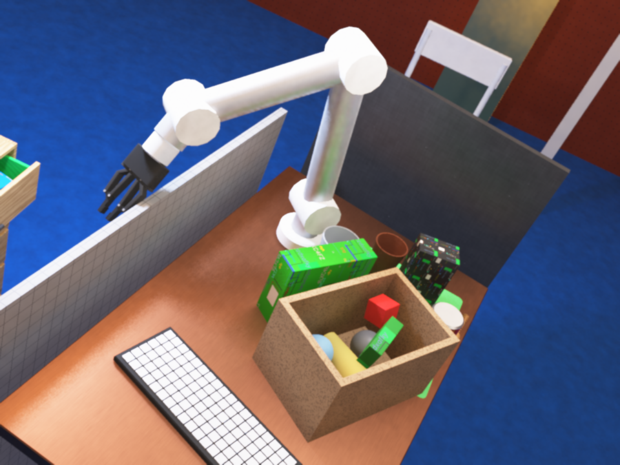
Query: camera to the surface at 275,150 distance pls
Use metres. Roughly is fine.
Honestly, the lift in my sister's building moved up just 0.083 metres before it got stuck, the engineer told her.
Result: 3.7
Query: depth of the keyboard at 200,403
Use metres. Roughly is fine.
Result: 1.3
